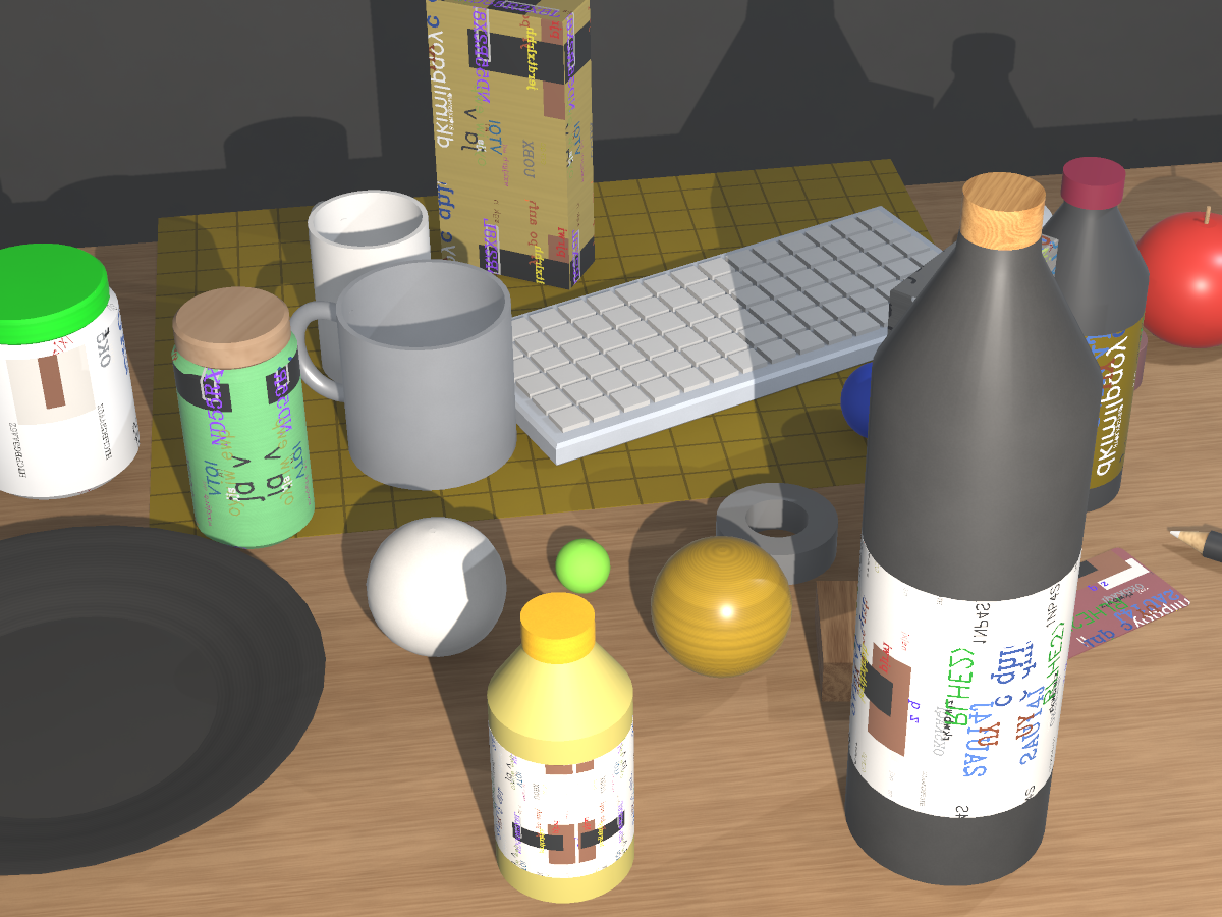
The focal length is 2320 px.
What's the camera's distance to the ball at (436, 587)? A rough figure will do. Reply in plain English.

Close to 42in.

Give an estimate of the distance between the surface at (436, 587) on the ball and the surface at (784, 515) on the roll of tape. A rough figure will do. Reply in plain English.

Around 8in.

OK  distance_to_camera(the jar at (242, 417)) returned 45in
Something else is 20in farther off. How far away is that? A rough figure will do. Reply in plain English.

That would be 65in.

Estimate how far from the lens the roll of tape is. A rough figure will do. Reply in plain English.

47in.

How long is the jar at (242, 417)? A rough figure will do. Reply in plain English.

It's 5in long.

